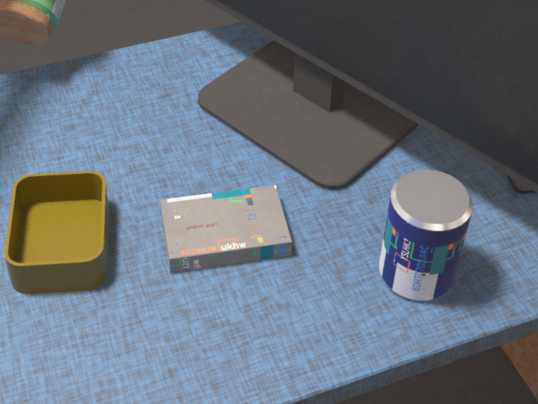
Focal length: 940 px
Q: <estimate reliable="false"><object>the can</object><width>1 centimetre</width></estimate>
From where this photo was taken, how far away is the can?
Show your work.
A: Real size ≈ 7.1 cm
Endpoints: (386, 225), (463, 244)
Size in pixels = √((463 − 386)² + (244 − 225)²) = 79 px
Depth = focal length × real size ÷ size in pixels = 940 × 7.1 ÷ 79 = 84.5 cm
